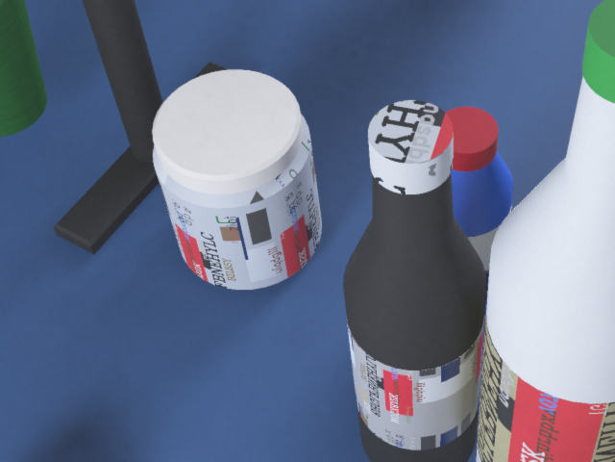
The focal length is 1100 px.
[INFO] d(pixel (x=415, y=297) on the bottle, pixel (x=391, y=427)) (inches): 4
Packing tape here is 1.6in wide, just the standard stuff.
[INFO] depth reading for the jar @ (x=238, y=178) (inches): 22
